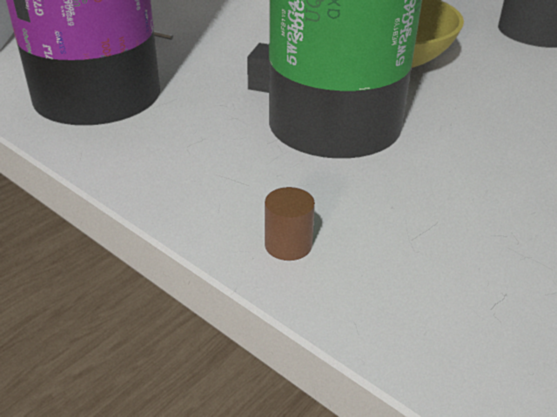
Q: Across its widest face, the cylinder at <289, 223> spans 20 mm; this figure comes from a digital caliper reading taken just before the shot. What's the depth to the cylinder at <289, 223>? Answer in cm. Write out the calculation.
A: True span = 2.0 cm (as stated)
Edge pixels: (265, 223), (312, 223)
Span in pixels = 312 - 265 = 47 px
Focal length ≈ 650 px
Distance from the camera = focal length × true span / span in pixels = 650 × 2.0 / 47 = 27.7 cm
